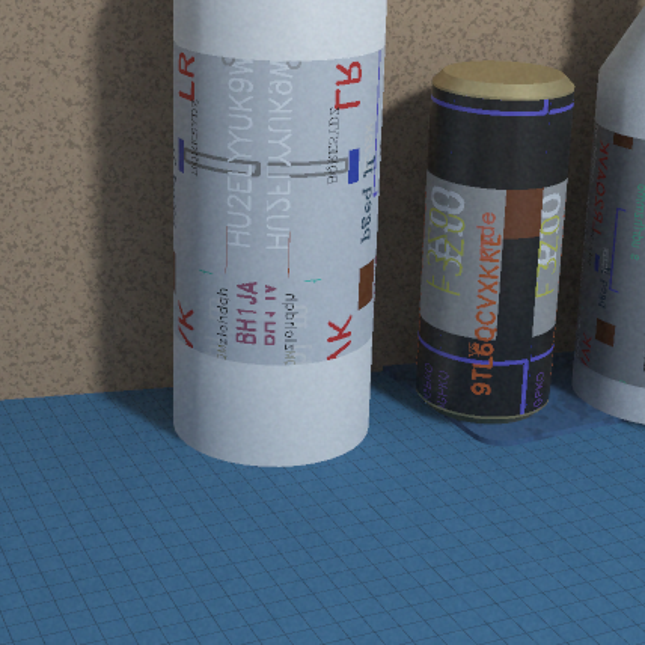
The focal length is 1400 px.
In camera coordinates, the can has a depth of 518 mm.
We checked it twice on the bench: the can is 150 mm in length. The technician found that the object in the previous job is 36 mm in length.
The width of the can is 55 mm.
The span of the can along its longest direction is 150 mm.
